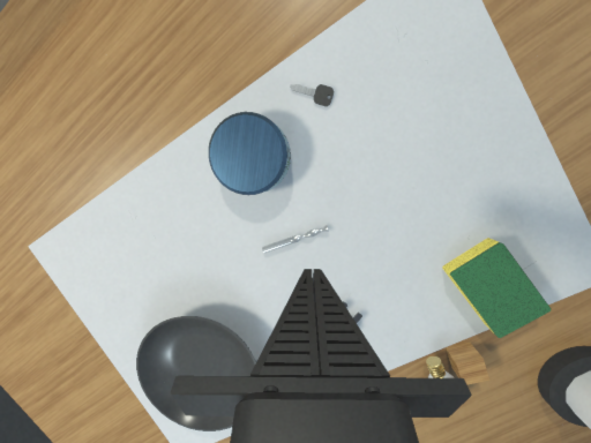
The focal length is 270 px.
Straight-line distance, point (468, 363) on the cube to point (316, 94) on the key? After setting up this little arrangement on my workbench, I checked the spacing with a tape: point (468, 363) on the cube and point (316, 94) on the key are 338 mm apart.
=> 338 mm
